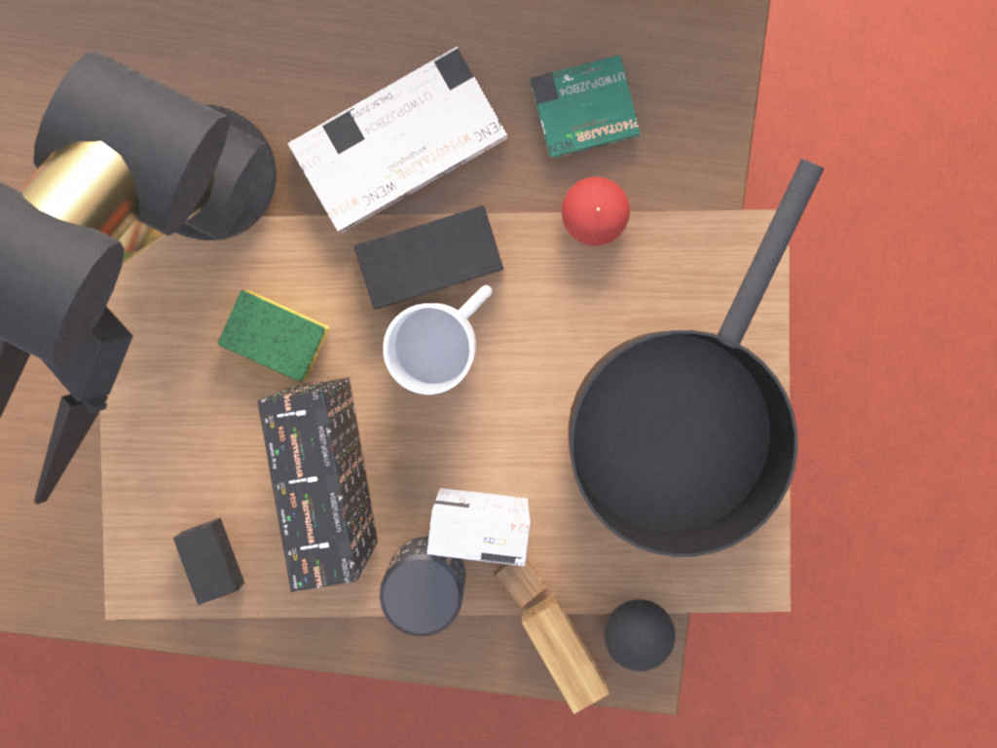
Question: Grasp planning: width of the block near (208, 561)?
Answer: The block near (208, 561): about 0.05 m.

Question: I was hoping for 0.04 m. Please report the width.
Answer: Somewhere near 0.05 m.

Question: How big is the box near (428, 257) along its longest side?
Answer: I'd put the box near (428, 257) at 0.12 m.

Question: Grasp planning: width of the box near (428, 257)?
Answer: 0.06 m wide.

